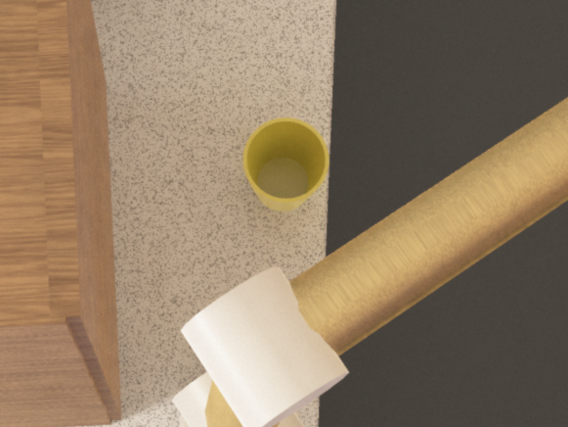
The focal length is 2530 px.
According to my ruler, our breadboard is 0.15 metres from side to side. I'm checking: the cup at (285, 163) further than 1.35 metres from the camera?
Yes

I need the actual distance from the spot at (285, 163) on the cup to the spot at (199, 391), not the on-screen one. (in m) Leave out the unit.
0.25

